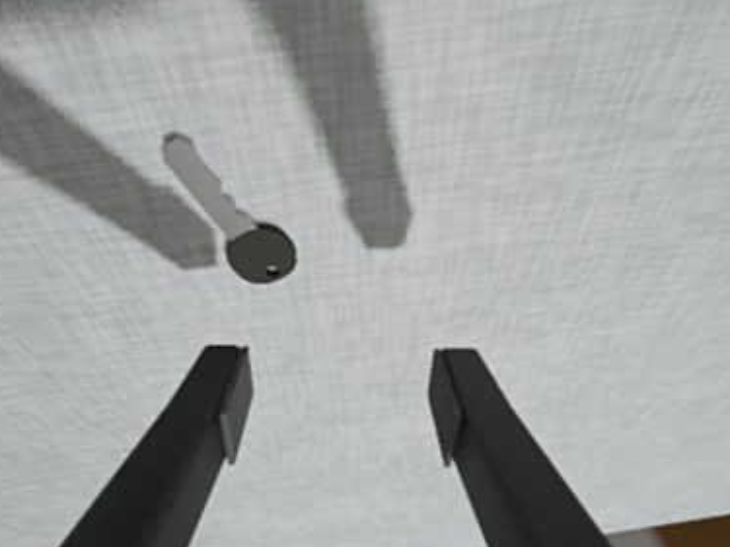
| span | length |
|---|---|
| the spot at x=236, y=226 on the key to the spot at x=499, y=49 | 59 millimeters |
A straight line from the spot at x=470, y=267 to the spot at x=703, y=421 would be 177 millimeters long.
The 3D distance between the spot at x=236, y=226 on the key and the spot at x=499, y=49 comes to 59 millimeters.
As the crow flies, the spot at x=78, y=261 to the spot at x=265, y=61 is 60 millimeters.
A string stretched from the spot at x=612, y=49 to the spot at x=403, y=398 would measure 112 millimeters.
